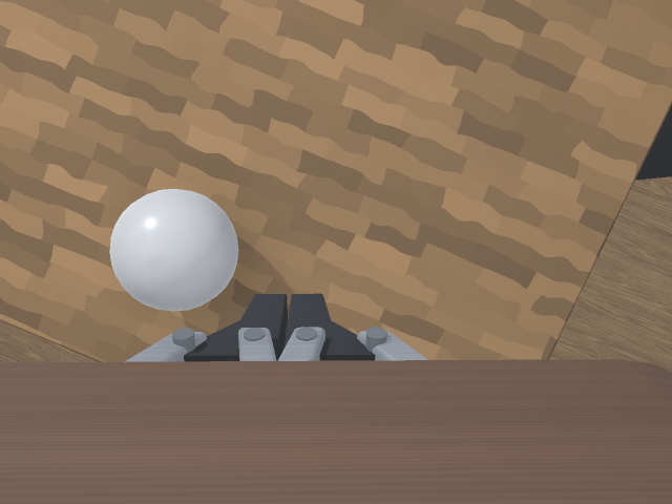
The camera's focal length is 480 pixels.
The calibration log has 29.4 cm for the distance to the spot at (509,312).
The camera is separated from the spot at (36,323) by 30.5 cm.
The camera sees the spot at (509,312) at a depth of 29.4 cm.
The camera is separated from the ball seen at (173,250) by 23.1 cm.
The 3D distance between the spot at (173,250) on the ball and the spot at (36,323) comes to 14.2 cm.
